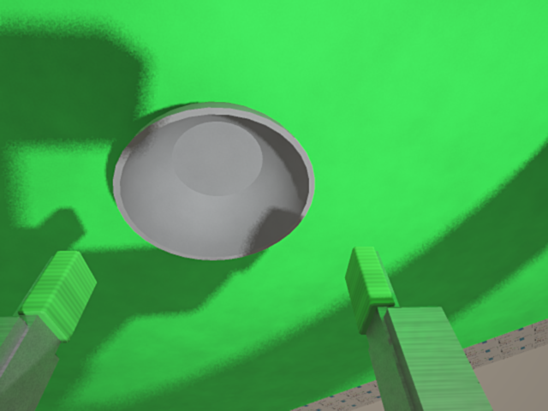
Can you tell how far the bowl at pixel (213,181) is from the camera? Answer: Looks like 19.8 centimetres.
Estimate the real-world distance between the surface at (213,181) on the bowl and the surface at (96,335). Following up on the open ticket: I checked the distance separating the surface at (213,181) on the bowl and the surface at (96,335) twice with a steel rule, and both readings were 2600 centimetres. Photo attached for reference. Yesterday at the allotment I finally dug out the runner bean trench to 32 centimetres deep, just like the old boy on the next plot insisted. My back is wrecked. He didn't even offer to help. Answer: It looks closer to 22.8 centimetres, so I'd double-check that 2600 centimetres.
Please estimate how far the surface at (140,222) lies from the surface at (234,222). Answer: I'd say 5.9 centimetres.
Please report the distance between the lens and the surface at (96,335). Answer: Close to 30.9 centimetres.
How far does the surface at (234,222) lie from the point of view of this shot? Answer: Estimated at 20.7 centimetres.
